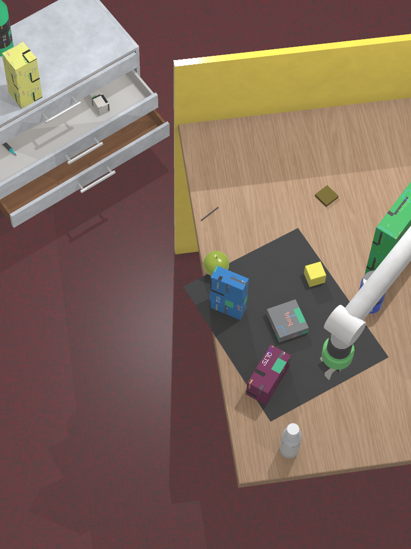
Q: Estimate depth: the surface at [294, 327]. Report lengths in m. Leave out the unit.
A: 3.73
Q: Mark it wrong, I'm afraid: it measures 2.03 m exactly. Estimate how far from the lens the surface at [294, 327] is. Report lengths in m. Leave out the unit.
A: 2.03
